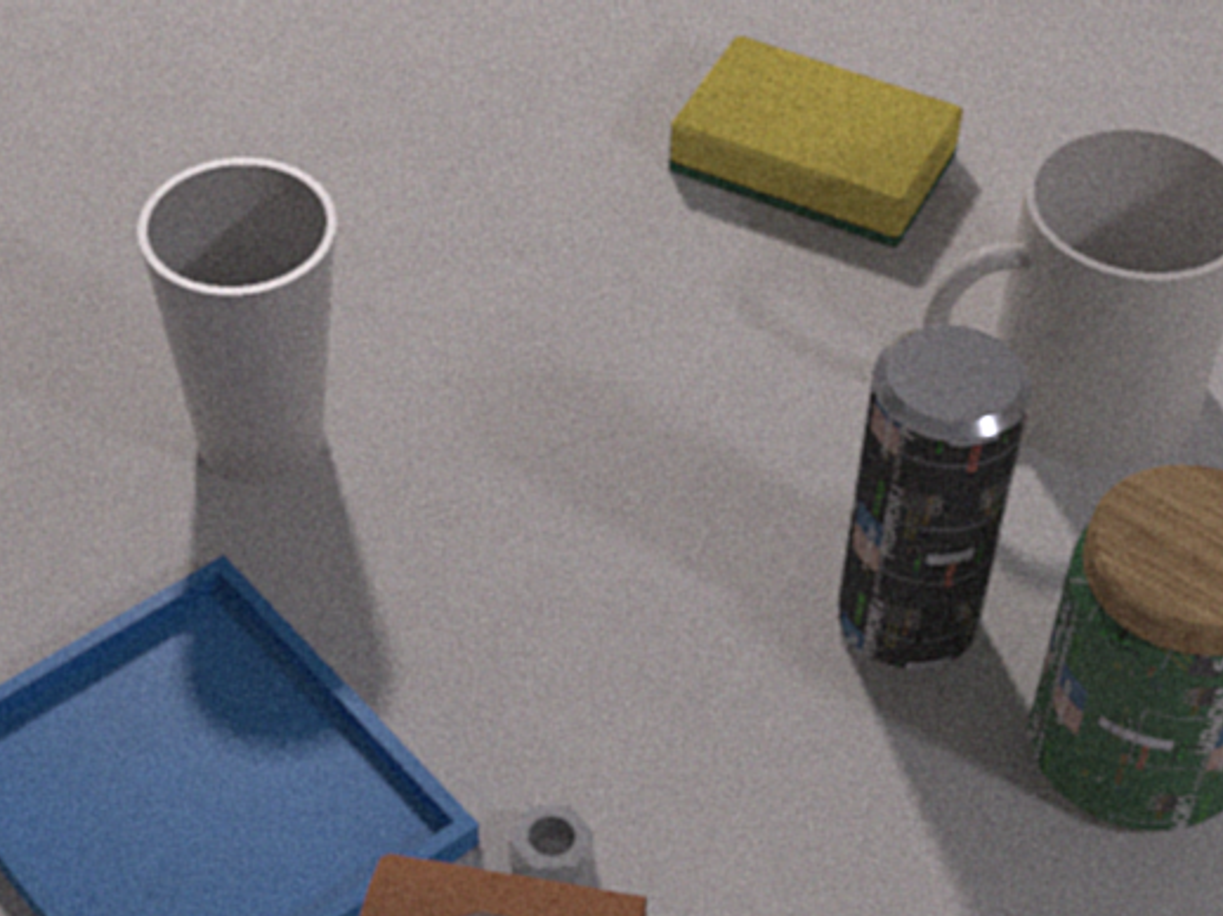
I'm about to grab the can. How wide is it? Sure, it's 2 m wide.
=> That 2 m doesn't fit this picture. I'd estimate 2 inches.
